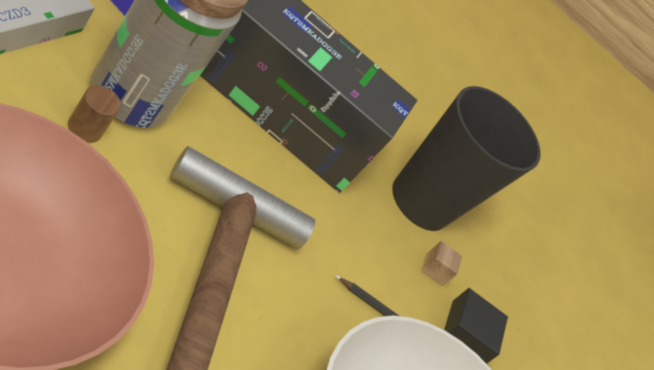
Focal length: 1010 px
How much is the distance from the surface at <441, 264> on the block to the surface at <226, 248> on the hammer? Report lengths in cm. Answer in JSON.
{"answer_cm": 20.6}
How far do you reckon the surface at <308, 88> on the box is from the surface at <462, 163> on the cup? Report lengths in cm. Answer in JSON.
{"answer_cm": 13.5}
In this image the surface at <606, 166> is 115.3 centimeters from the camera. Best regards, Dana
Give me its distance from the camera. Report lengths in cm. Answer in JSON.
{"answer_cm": 115.3}
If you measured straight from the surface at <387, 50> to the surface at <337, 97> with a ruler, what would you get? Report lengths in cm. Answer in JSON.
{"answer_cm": 24.3}
